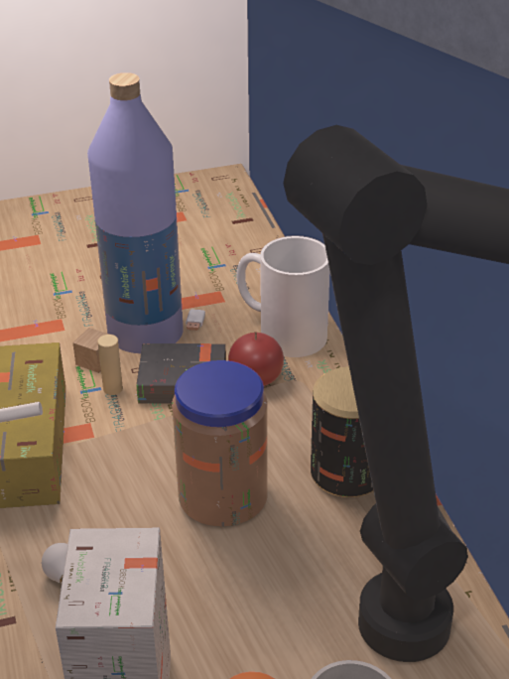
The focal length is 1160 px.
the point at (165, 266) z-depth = 1258 millimetres
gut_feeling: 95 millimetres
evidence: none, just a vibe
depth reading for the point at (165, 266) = 1258 millimetres
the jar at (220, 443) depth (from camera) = 1027 millimetres
